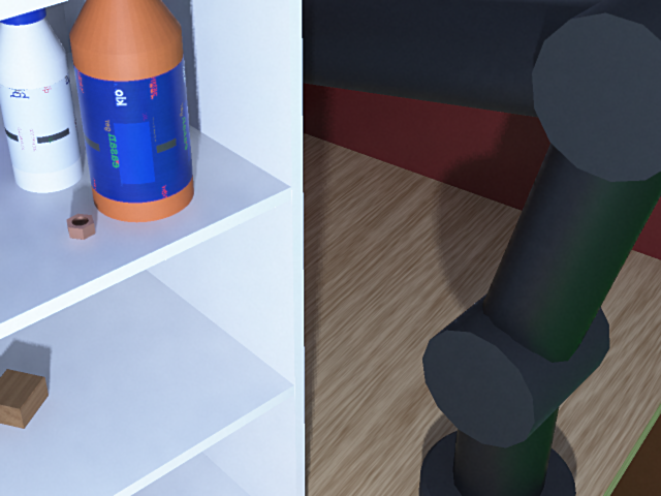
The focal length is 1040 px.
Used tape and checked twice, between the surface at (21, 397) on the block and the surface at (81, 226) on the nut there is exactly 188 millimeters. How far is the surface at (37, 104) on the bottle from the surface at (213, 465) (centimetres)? ~45.1 cm
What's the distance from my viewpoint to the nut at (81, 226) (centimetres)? ~65.8 cm
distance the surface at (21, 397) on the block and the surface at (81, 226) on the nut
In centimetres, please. 18.8 cm
